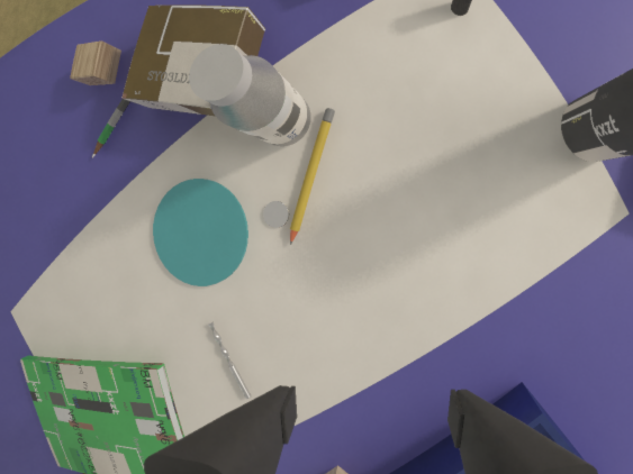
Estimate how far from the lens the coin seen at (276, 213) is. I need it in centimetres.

about 32.1cm

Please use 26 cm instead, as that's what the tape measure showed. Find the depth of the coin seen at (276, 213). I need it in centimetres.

26cm

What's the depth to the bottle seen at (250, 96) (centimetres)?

about 16.8cm

